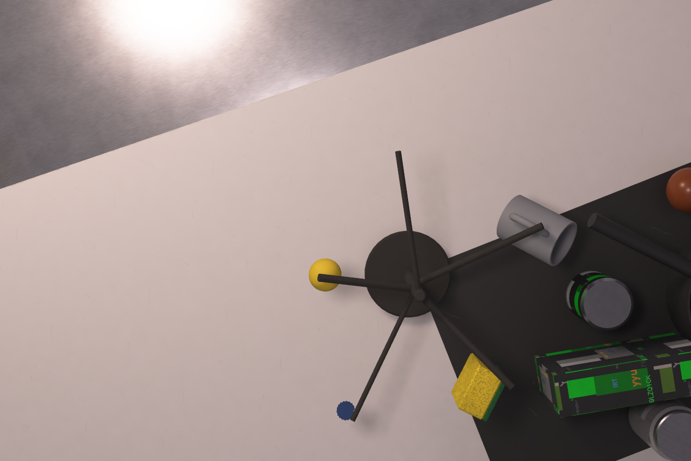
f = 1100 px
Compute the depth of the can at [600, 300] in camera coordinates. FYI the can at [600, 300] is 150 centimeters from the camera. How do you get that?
Depth ~ 150.0 cm (your figure)
So the depth is 150.0 cm.
